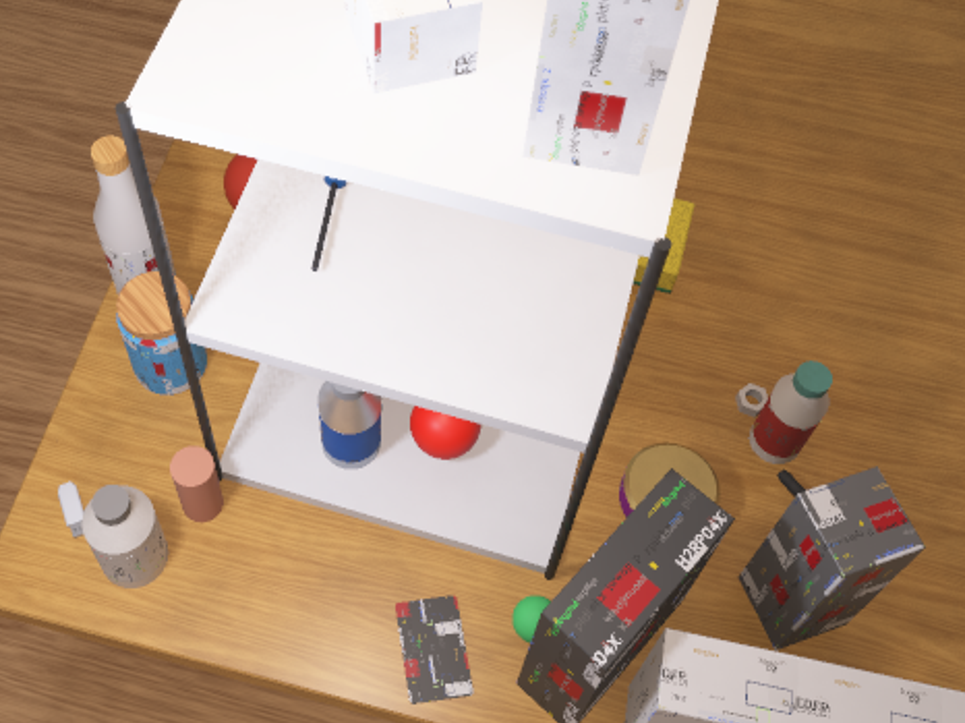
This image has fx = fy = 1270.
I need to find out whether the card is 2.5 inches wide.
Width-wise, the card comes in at 2.2 inches.
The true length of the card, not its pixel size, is 3.3 inches.
